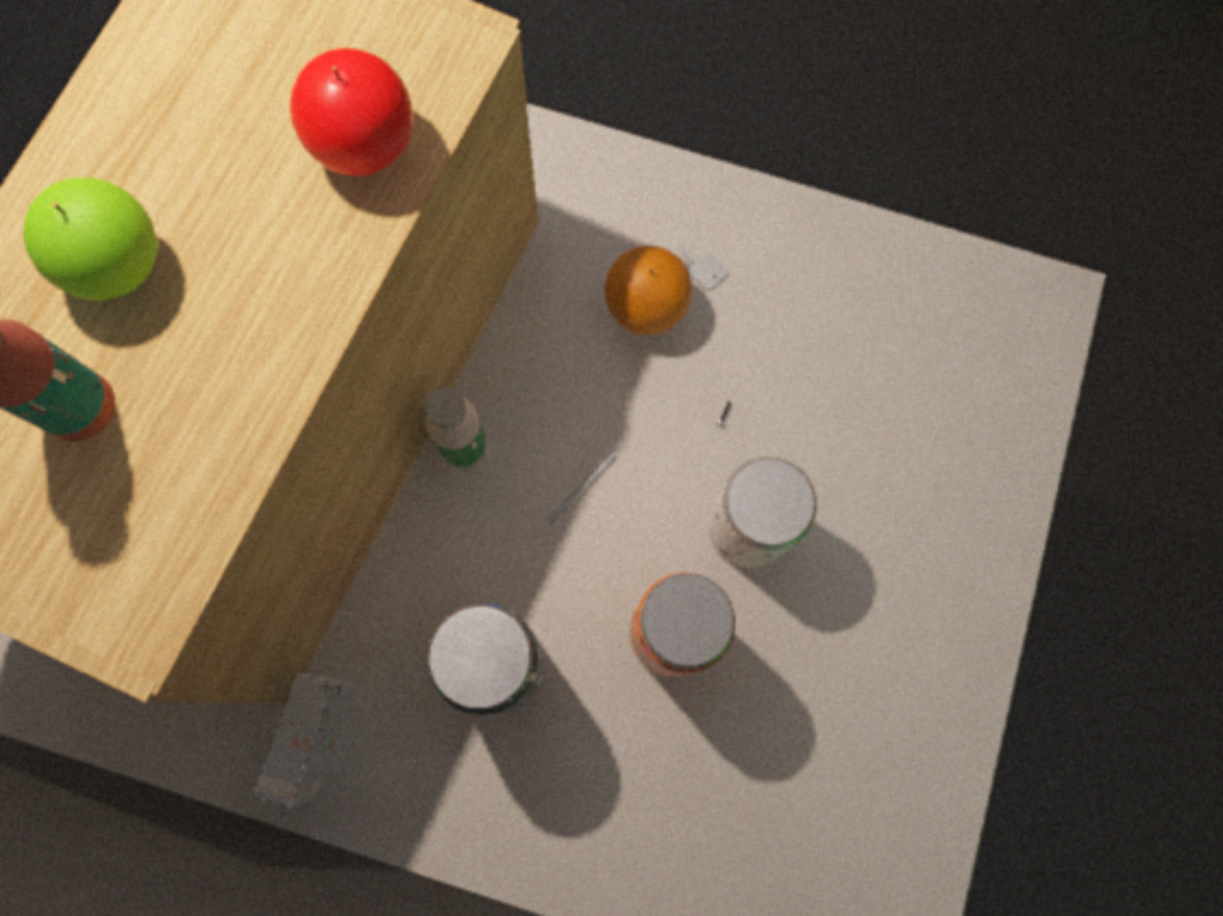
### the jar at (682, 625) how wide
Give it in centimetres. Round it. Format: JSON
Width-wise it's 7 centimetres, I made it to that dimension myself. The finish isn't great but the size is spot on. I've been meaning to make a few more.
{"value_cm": 7}

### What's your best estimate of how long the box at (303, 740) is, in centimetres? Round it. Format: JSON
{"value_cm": 9}

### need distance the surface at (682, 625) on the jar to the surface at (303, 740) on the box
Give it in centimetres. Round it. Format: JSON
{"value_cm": 29}

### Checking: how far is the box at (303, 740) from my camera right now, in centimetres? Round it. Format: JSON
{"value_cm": 72}

